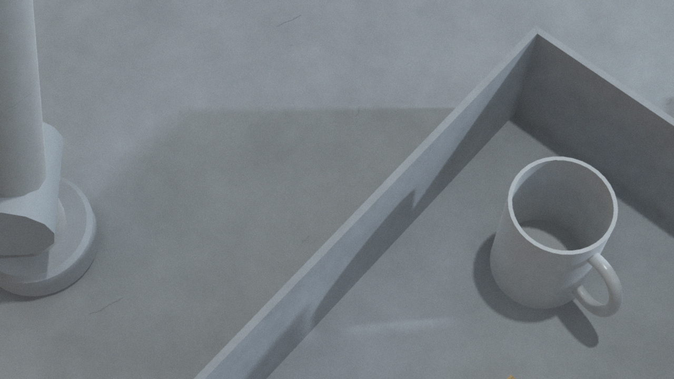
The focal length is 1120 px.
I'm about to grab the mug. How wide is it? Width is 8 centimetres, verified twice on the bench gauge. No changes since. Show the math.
True size ≈ 8.0 cm (as stated)
No estimate is needed, so the answer is 8.0 cm.
